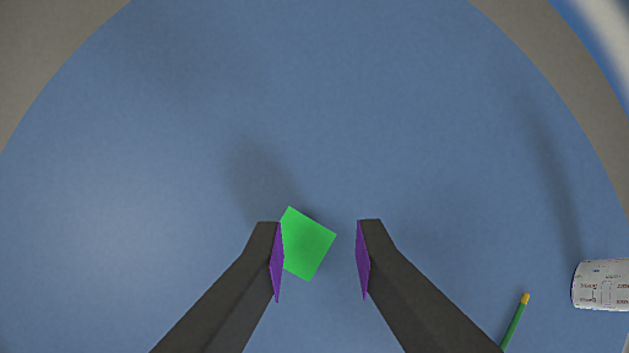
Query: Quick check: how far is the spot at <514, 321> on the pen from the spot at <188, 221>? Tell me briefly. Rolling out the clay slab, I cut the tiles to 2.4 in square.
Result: It comes to 11.9 in.
